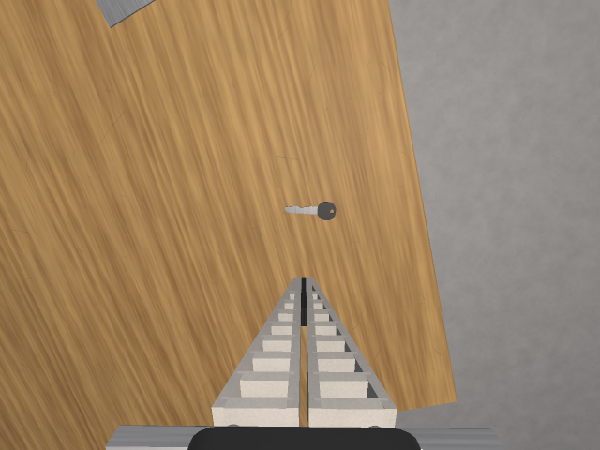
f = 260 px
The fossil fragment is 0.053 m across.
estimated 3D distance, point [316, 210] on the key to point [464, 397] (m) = 1.327
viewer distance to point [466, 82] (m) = 0.871
